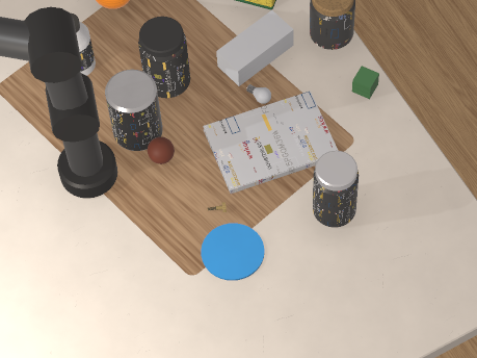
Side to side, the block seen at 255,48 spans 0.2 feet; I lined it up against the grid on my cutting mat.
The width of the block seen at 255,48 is 0.2 feet.
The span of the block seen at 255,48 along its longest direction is 0.4 feet.
